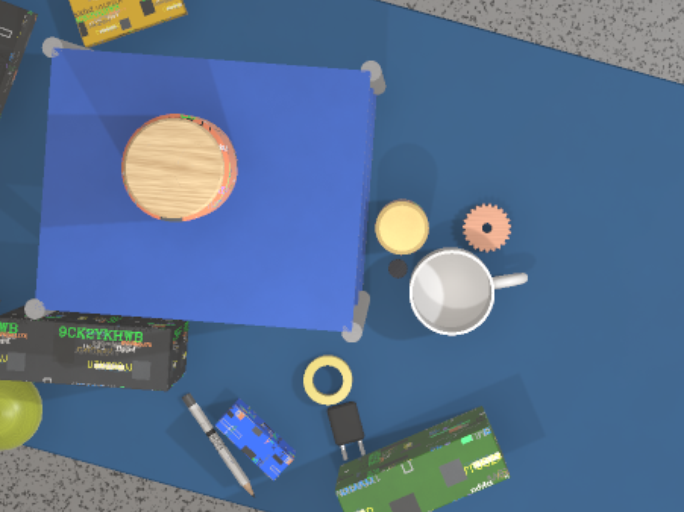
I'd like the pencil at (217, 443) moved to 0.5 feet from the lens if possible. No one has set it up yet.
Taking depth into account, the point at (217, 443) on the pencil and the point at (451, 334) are 0.9 feet apart.
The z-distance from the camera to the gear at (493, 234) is 9 feet.
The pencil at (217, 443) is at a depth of 9.1 feet.
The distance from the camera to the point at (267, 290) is 7.4 feet.
